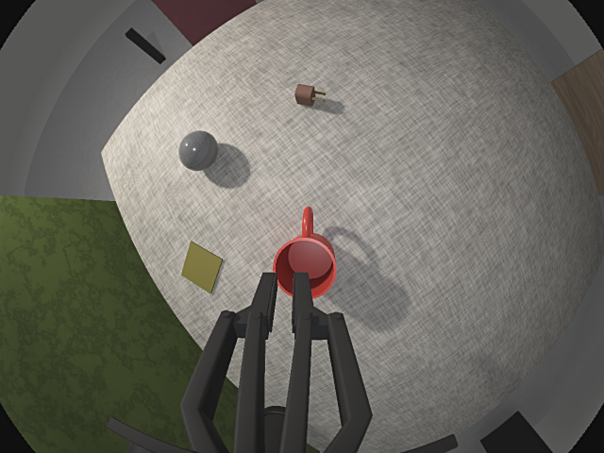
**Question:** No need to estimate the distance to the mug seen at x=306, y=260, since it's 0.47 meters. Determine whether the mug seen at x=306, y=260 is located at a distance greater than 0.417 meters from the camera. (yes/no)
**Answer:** yes

